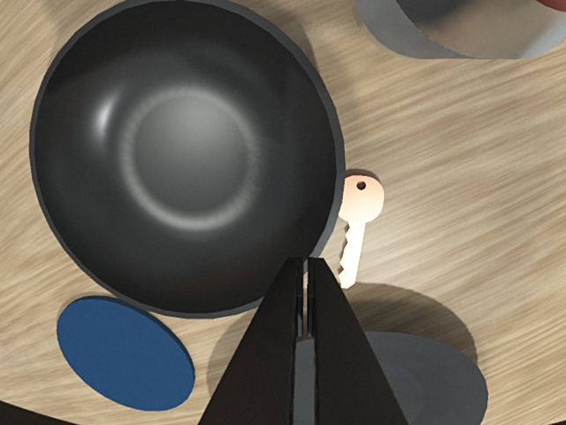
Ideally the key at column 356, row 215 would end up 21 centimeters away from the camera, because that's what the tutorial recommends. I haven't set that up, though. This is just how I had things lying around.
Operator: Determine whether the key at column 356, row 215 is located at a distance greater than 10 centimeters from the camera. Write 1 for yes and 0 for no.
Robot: 1
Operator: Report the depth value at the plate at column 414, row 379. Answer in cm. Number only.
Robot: 19
